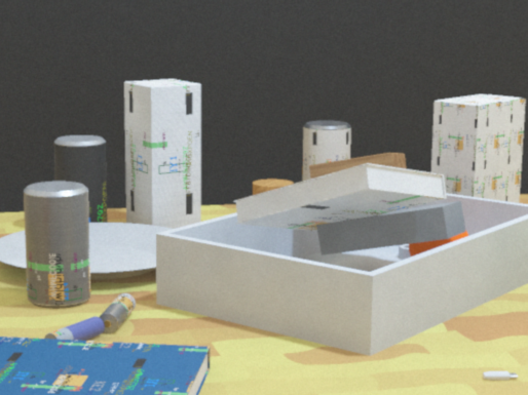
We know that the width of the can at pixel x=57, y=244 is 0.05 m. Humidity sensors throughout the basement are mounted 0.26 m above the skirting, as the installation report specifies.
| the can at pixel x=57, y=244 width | 0.05 m |
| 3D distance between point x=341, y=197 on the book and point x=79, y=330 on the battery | 0.224 m |
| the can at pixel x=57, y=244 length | 0.102 m |
